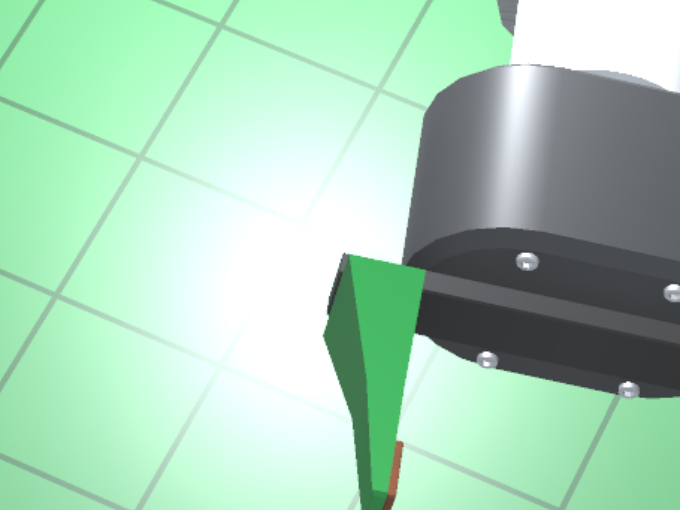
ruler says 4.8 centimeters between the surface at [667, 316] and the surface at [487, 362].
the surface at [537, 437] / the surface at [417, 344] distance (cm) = 4.3
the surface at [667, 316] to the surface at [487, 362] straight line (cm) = 4.8
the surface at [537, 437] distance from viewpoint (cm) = 89.2
